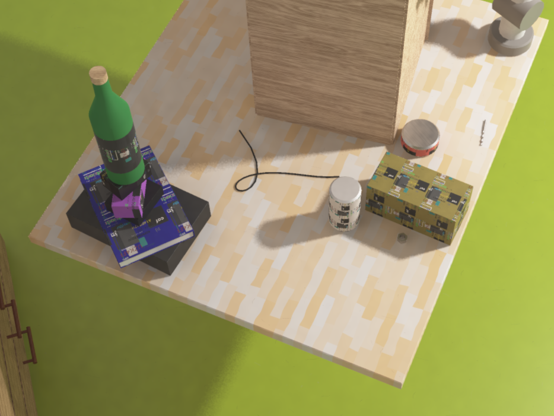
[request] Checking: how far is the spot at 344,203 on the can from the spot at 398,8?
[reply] 0.41 m
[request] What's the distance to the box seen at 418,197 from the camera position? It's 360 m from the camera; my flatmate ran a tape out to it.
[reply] Roughly 2.07 m. The 360 m figure must have the wrong number or unit.
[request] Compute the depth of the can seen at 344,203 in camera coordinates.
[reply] 2.05 m
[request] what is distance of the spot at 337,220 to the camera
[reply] 2.11 m
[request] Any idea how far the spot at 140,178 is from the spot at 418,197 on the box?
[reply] 0.57 m
